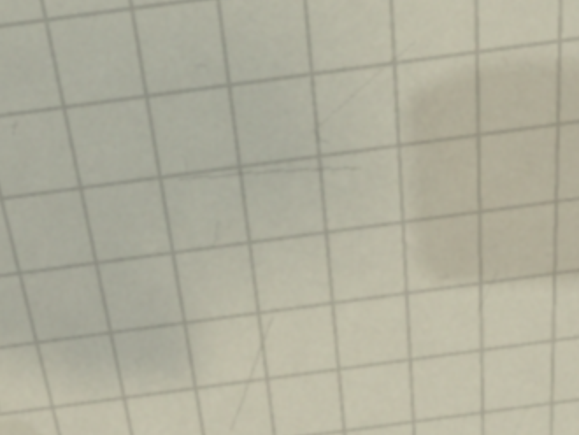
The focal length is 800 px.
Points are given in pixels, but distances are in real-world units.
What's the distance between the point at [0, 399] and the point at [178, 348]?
Approx. 3 centimeters
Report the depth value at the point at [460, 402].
Approx. 13.4 centimeters
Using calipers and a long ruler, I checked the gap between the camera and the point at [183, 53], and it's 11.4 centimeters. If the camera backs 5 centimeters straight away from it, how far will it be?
16.4 centimeters
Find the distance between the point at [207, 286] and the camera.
Approx. 12.4 centimeters
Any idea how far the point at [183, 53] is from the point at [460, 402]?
Approx. 7.2 centimeters
